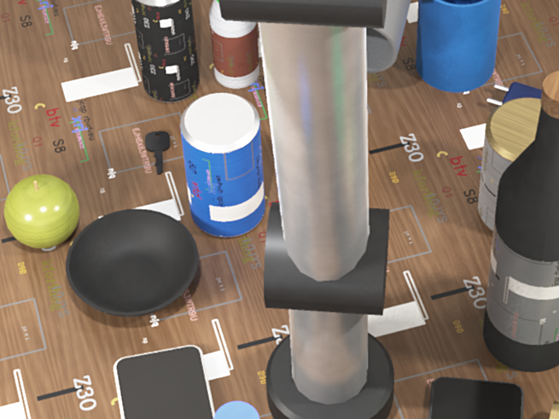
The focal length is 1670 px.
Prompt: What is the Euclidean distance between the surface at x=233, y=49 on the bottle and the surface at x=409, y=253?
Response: 26 centimetres.

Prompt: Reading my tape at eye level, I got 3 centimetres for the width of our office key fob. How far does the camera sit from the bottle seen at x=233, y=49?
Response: 152 centimetres.

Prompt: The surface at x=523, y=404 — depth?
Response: 133 centimetres.

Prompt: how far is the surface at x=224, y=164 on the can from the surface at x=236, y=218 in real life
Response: 7 centimetres.

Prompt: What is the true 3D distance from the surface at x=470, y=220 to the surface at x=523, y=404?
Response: 19 centimetres.

